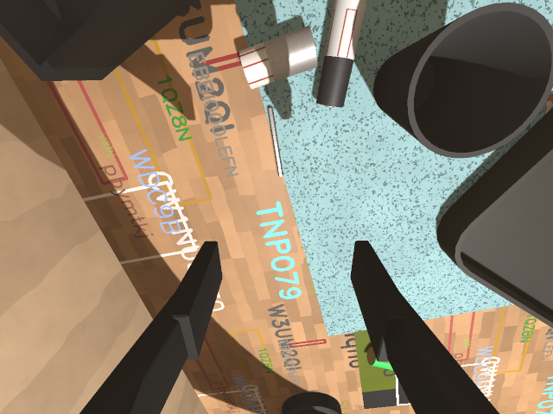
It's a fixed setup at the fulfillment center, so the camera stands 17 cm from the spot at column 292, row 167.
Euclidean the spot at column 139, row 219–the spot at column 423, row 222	20 cm.
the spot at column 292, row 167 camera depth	17 cm.
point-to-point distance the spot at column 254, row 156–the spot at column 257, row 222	4.7 cm.
